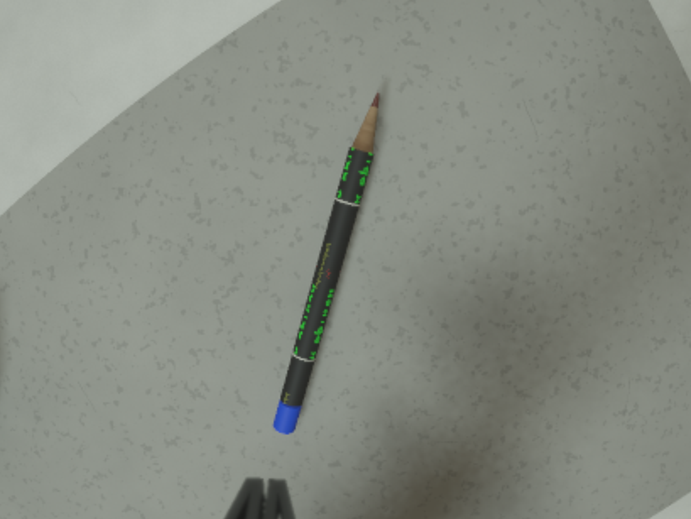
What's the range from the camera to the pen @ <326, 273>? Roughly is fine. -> approx. 9 inches
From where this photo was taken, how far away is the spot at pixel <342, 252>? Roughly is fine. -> approx. 9 inches
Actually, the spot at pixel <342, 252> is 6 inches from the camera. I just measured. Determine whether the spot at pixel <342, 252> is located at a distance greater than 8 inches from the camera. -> no
